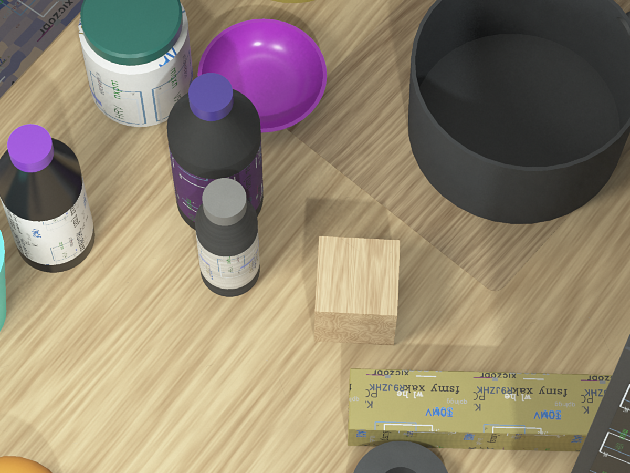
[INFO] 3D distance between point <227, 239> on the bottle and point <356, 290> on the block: 0.1 metres
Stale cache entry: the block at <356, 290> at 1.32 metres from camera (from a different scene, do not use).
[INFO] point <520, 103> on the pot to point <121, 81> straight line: 0.31 metres
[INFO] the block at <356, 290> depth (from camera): 1.36 metres
